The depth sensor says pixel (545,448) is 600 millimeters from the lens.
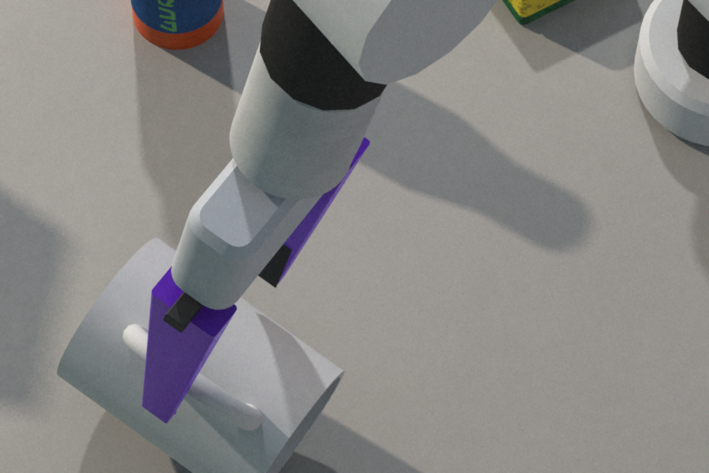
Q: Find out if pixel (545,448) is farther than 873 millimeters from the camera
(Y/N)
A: N
